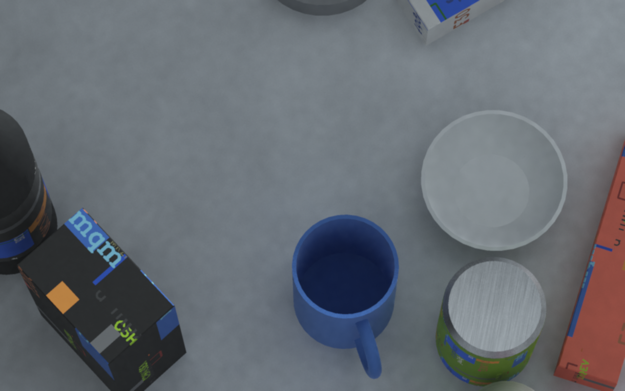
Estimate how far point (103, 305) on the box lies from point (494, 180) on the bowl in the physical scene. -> Around 0.35 m
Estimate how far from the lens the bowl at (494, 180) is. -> Around 1.84 m
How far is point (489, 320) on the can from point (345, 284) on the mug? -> Around 0.16 m
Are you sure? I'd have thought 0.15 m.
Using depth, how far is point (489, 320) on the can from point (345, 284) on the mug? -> Around 0.16 m
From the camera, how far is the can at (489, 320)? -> Around 1.7 m
